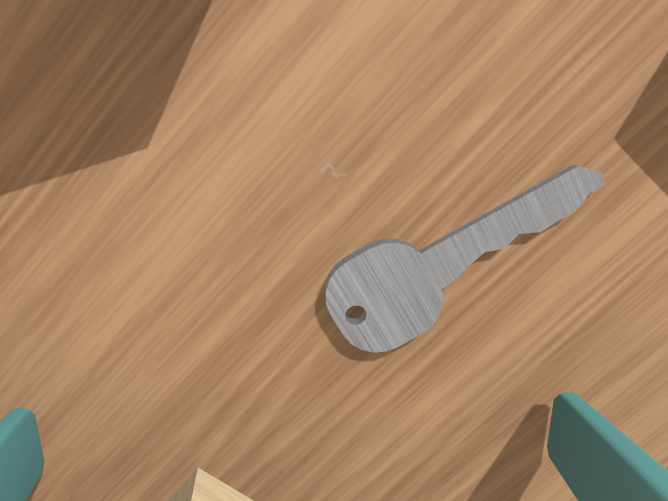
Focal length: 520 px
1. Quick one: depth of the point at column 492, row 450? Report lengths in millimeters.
115 millimeters.
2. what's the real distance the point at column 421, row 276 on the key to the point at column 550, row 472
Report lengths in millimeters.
Around 58 millimeters, point to point.
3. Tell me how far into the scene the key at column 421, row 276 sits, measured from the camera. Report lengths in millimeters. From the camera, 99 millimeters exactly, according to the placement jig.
The answer is 99 millimeters.
